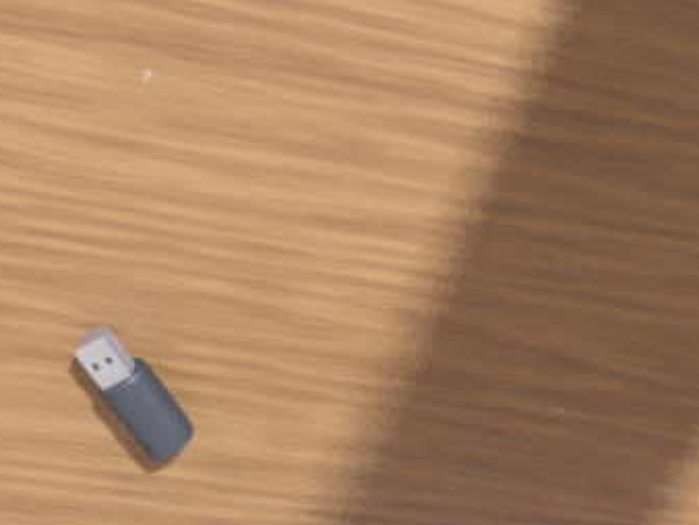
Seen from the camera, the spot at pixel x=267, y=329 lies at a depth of 237 millimetres.
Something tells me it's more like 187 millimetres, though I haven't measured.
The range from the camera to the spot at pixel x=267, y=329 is 237 millimetres.
